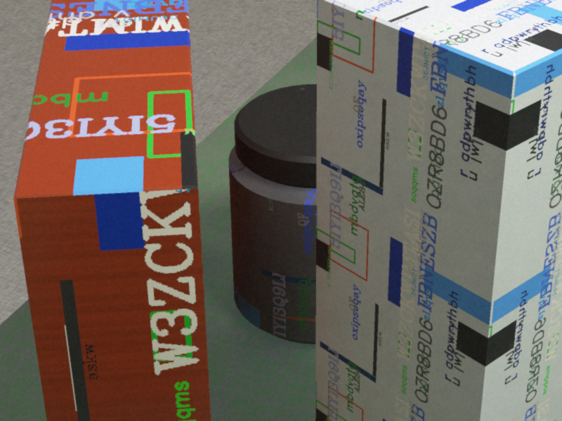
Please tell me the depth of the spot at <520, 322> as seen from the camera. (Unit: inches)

The range from the camera to the spot at <520, 322> is 13.8in.

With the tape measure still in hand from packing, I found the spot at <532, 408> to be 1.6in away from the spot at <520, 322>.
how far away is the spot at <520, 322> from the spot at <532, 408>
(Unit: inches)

The segment joining the spot at <532, 408> and the spot at <520, 322> has a length of 1.6in.

